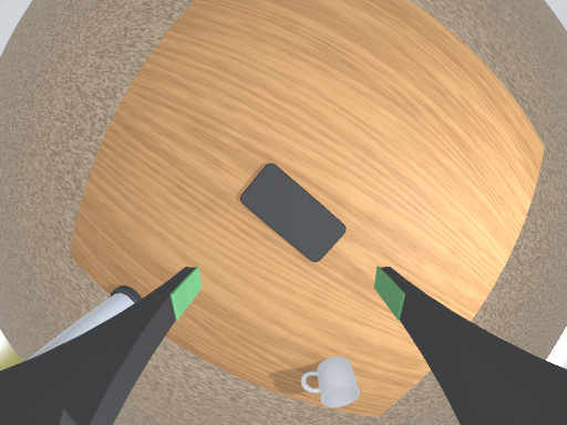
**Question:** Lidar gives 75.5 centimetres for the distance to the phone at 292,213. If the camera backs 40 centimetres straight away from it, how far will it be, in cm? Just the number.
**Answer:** 115.5

